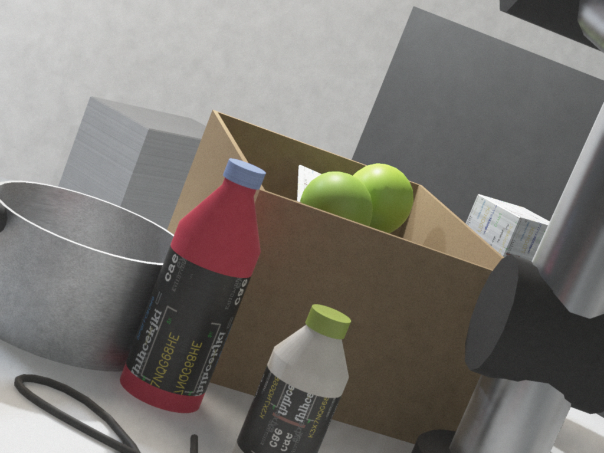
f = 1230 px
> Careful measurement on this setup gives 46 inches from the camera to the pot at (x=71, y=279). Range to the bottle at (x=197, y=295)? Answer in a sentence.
It's 45.4 inches away.
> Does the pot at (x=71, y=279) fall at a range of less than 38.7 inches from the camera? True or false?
false
